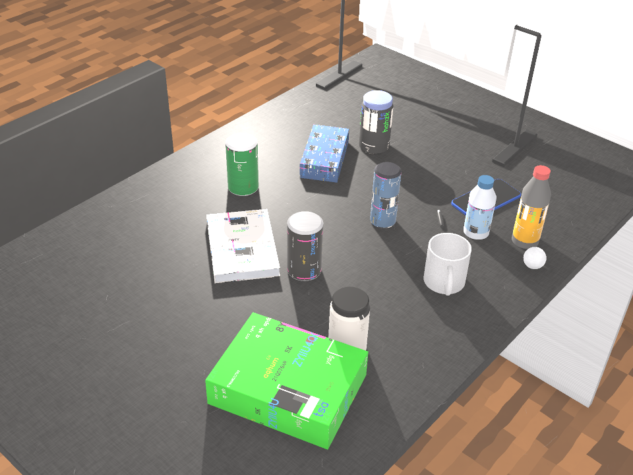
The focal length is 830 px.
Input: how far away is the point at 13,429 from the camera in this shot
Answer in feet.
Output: about 4.3 ft
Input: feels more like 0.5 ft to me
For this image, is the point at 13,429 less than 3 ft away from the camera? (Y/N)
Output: N
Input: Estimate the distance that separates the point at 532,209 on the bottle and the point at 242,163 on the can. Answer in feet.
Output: about 1.9 ft
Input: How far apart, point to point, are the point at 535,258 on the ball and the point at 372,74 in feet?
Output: about 2.6 ft
